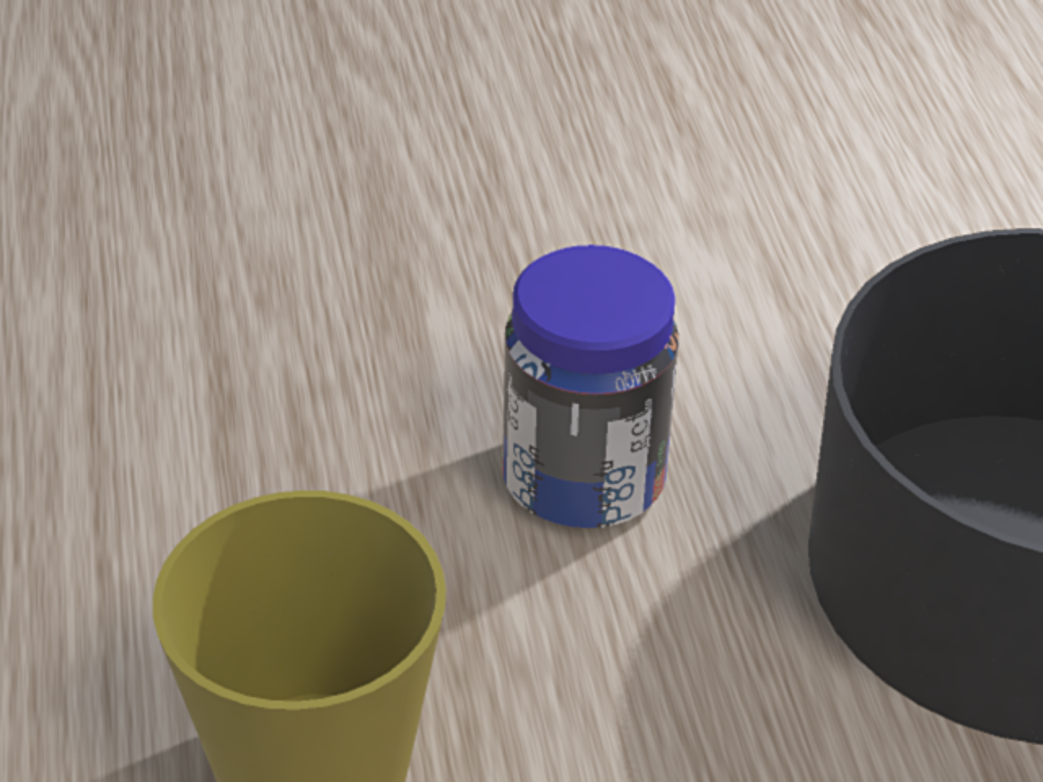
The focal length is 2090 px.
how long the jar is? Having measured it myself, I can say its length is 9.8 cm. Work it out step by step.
Real span = 9.8 cm, as given
No estimate is needed, so the answer is 9.8 cm.
